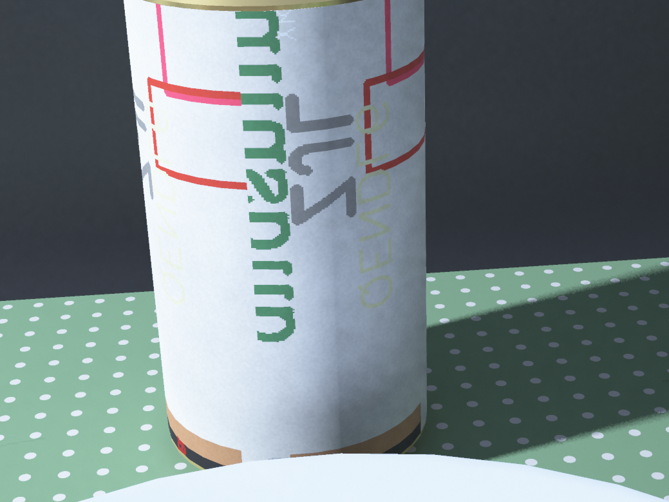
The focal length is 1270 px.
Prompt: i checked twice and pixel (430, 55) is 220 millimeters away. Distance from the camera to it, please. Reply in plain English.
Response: Relative to the camera, pixel (430, 55) sits at a depth of 220 millimeters.

